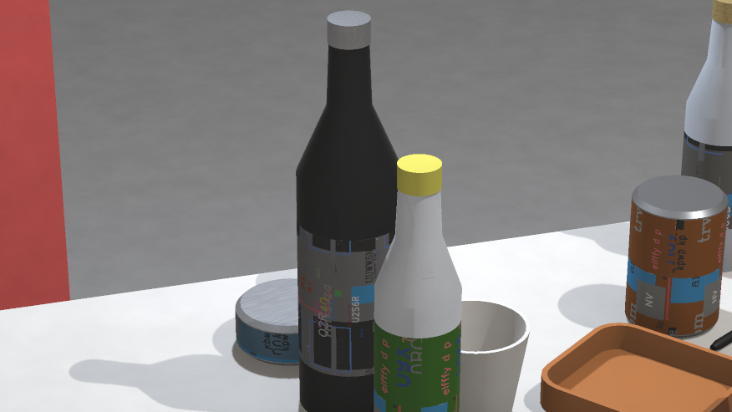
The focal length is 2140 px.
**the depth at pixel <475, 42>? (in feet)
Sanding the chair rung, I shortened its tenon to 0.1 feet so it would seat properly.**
14 feet.

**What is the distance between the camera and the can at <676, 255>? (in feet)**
5.4 feet.

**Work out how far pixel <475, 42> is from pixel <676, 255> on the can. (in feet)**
8.7 feet.

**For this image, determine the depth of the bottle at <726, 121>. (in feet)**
5.6 feet.

